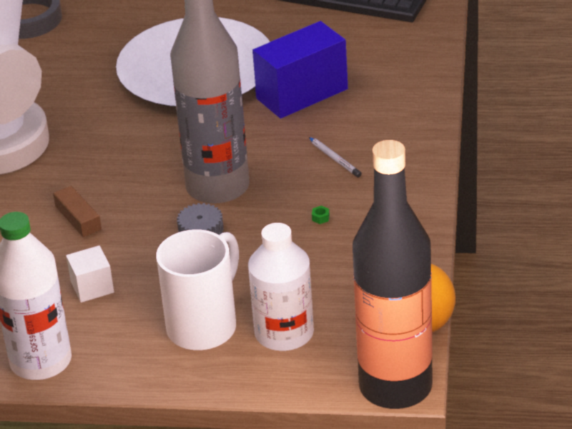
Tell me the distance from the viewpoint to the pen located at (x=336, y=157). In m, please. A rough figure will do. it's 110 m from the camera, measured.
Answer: It looks closer to 2.2 m, so I'd double-check that 110 m.
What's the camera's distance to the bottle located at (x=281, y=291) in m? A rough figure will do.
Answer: 1.9 m.
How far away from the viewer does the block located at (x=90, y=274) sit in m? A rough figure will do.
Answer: 2 m.
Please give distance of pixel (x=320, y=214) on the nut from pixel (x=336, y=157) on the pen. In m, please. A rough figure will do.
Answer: 0.1 m.
